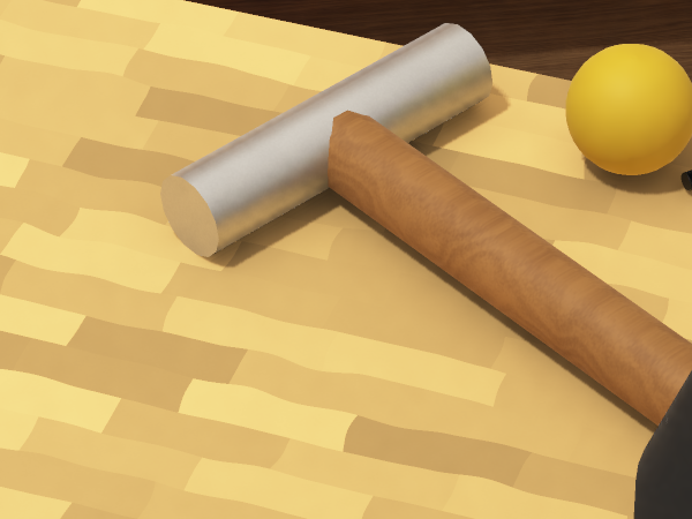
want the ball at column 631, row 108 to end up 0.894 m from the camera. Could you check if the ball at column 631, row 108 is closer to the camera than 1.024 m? no
